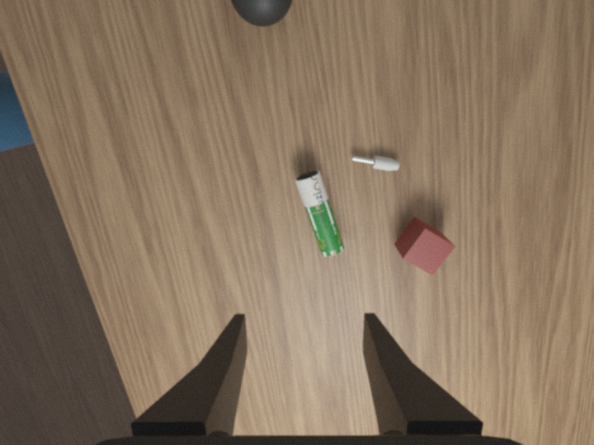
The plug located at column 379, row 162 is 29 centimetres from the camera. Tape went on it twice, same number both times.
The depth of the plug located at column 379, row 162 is 29 centimetres.
